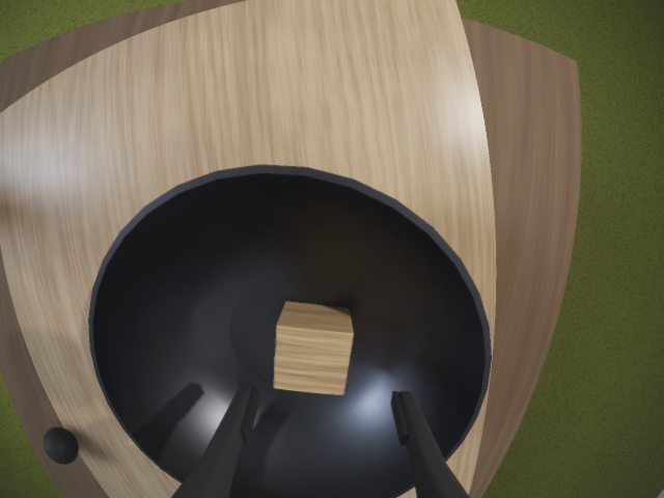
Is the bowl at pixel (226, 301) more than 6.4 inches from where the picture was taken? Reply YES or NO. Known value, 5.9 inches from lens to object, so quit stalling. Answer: NO
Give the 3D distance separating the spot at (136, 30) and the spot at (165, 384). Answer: 7.9 inches
